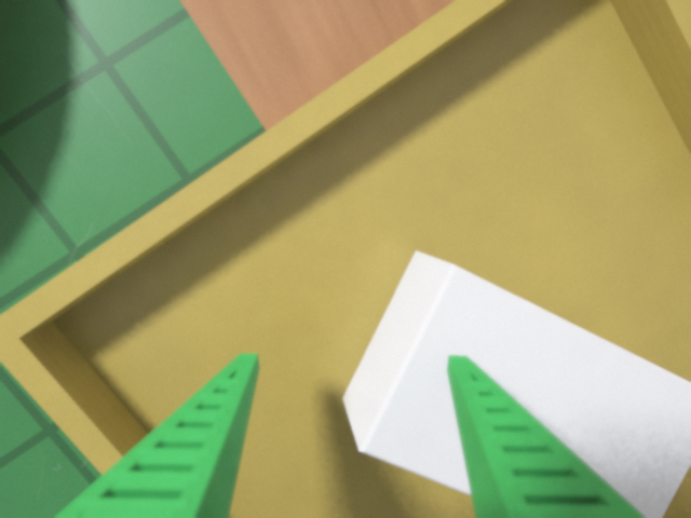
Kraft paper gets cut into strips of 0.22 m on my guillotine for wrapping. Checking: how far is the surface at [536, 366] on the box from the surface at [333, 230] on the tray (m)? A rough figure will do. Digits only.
0.06
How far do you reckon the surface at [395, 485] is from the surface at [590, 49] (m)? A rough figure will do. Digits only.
0.14
